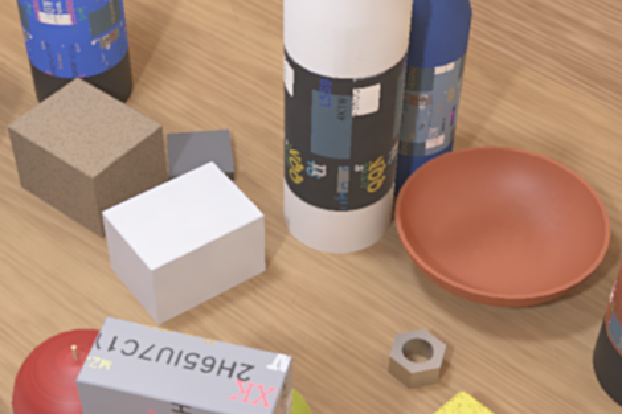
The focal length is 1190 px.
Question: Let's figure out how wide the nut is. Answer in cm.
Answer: 3.2 cm.

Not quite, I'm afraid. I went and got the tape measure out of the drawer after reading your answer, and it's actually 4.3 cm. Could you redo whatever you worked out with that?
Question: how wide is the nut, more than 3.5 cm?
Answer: Yes.

